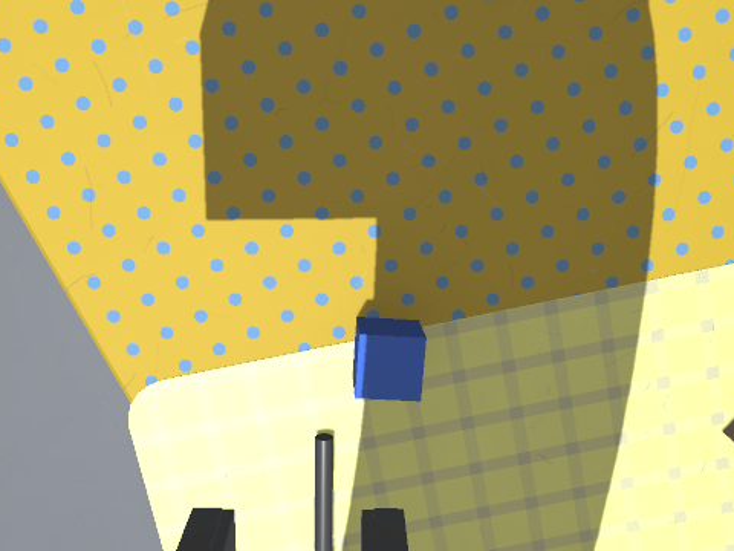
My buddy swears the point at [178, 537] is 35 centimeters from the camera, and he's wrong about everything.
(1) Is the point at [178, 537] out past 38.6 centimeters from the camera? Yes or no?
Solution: no
